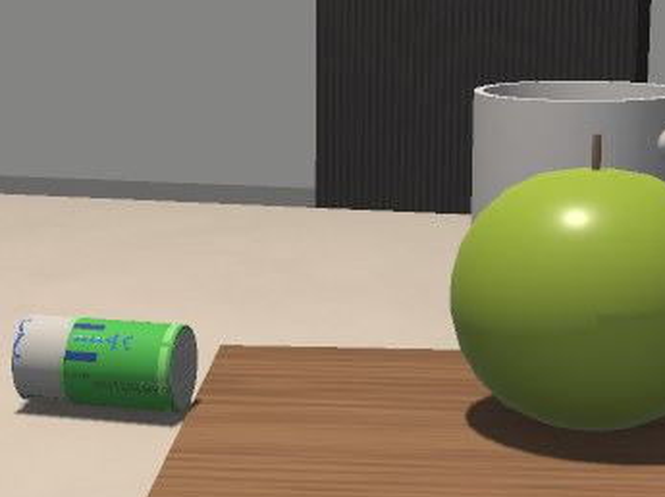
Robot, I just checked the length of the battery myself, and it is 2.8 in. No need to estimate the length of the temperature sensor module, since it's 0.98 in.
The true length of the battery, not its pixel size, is 2.8 in.
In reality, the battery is 1.3 in wide.
